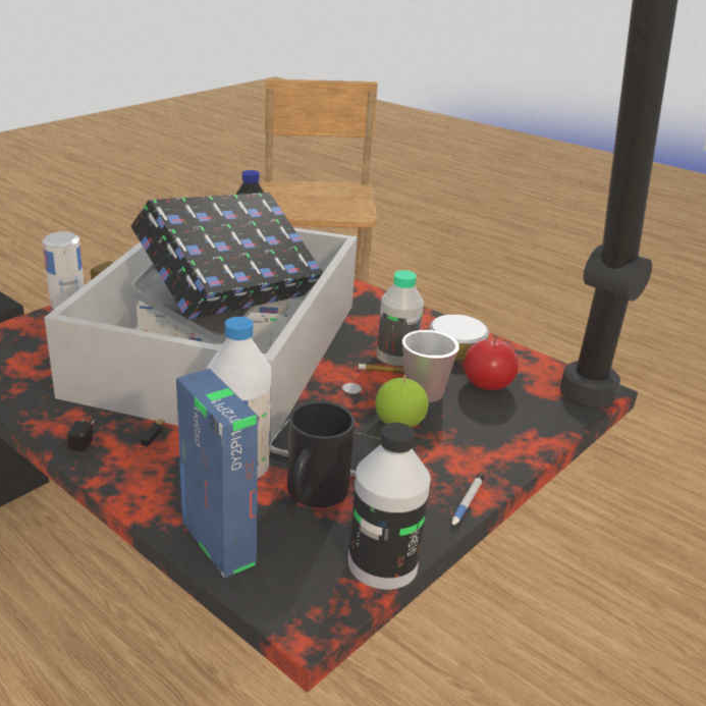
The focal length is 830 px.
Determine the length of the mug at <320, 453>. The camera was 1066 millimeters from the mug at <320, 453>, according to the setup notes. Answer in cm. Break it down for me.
Depth ≈ 106.6 cm, as given
Opposite edges: (317, 506), (322, 401)
Size in the image = sqrt((322 - 317)^2 + (506 - 401)^2) = 105 px
True size = depth * size in the image / focal length = 106.6 * 105 / 830 = 13.5 cm
